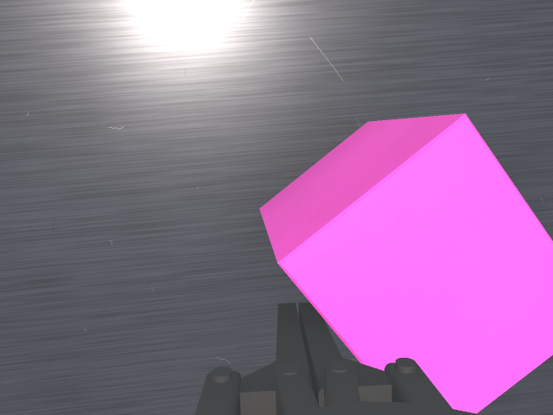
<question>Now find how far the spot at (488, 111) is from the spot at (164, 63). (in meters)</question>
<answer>Approx. 0.155 m</answer>
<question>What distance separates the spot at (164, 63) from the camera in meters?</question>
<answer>Approx. 0.212 m</answer>
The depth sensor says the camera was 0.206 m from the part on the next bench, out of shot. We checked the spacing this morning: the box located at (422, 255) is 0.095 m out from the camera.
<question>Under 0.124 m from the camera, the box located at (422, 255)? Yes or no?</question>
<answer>Yes</answer>
